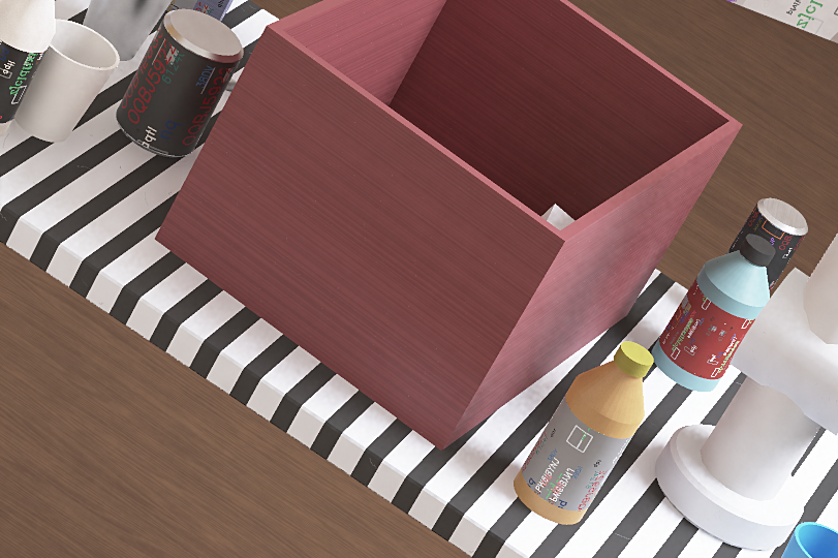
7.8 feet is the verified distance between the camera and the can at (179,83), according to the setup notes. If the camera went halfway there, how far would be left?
3.9 feet
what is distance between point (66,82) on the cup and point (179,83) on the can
0.3 feet
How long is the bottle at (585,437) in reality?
0.4 feet
